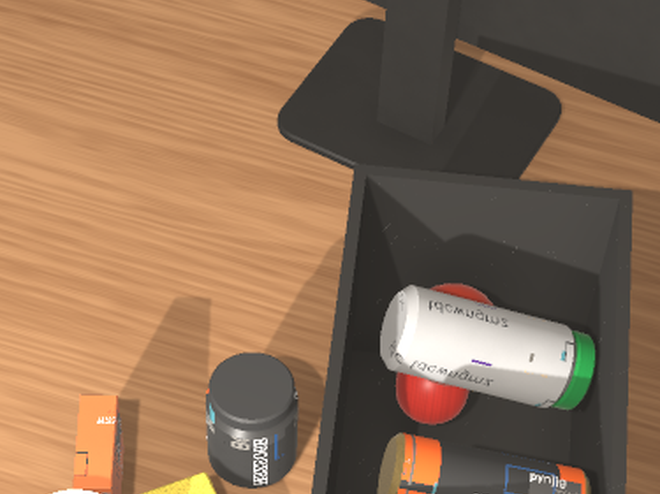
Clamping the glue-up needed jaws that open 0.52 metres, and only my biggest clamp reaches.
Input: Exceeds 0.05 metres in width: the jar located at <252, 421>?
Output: Yep.
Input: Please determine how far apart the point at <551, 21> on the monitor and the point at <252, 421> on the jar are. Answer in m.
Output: 0.42 metres.
